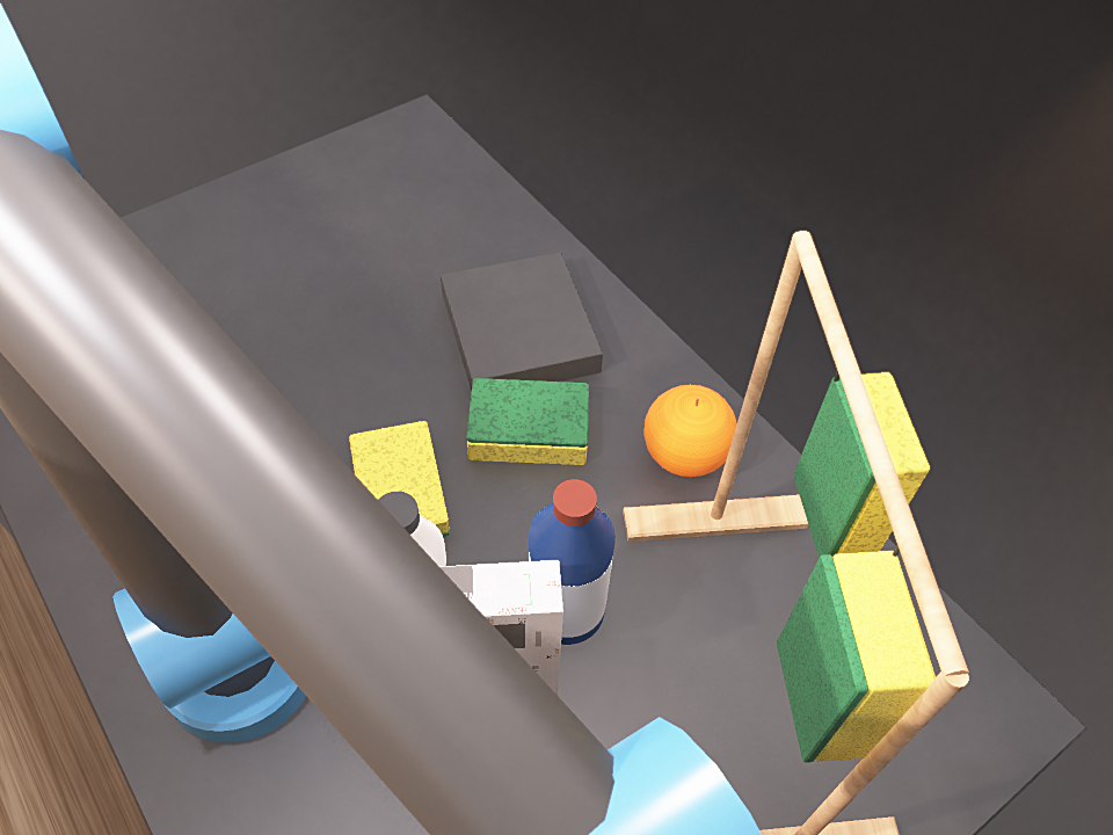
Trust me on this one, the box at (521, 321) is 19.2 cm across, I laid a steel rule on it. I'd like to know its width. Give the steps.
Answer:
Actual span = 19.2 cm (as stated)
Answer: 19.2 cm
